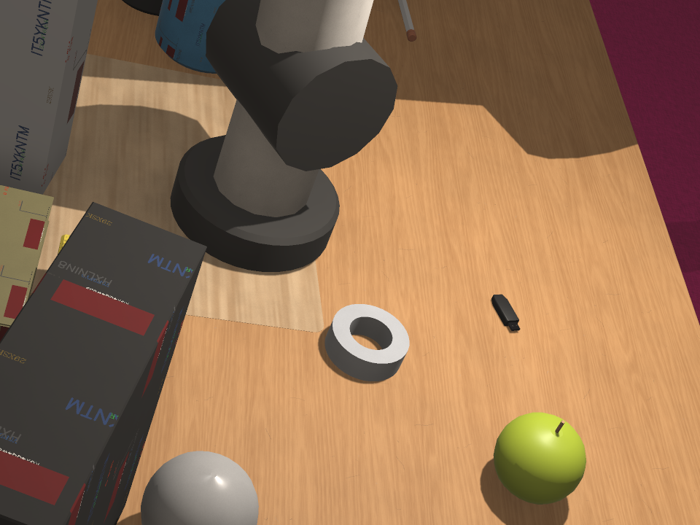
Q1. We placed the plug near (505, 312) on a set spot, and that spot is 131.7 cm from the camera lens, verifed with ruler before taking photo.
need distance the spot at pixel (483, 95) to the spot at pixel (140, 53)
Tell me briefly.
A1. Straight line: 45.8 cm.

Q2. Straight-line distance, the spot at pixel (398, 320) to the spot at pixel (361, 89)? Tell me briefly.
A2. Straight line: 23.6 cm.

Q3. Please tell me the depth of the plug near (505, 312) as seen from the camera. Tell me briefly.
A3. It's 131.7 cm.

